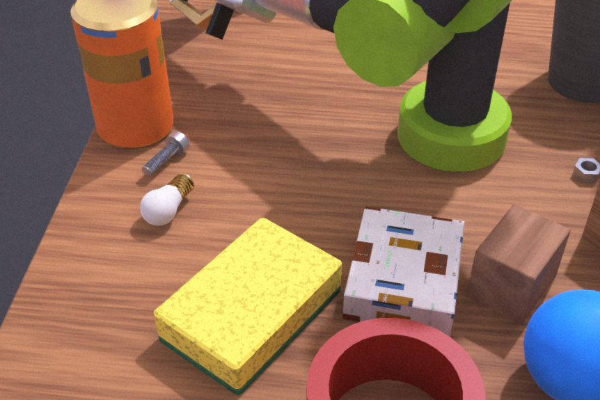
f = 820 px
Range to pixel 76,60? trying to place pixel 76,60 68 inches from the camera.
about 82 inches
